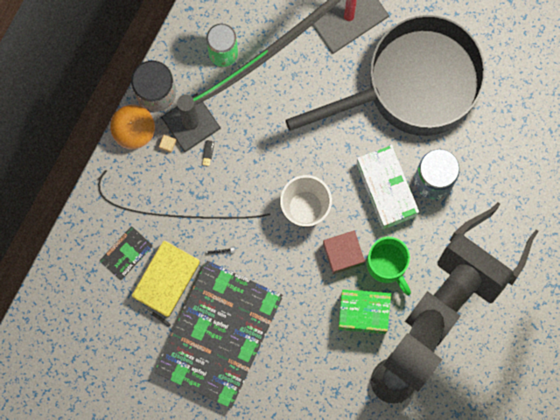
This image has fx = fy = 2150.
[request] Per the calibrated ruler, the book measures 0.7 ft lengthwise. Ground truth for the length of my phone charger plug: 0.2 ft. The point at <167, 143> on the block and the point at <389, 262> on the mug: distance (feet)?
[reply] 1.4 ft
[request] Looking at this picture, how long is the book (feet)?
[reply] 0.7 ft
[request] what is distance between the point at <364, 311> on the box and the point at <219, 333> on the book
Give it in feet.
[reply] 0.8 ft
